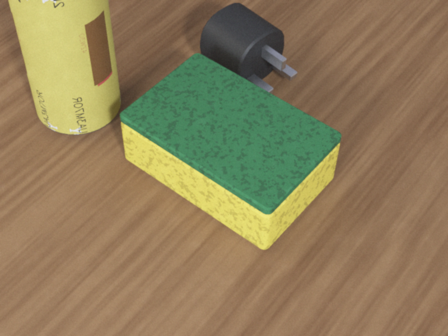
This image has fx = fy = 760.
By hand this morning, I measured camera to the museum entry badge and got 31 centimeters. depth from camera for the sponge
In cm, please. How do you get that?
Actual size ≈ 11.4 cm
Edges: (149, 89), (313, 199)
Size in pixels = √((313 − 149)² + (199 − 89)²) = 197 px
Depth = focal length × actual size / size in pixels = 760 × 11.4 / 197 = 44.0 cm
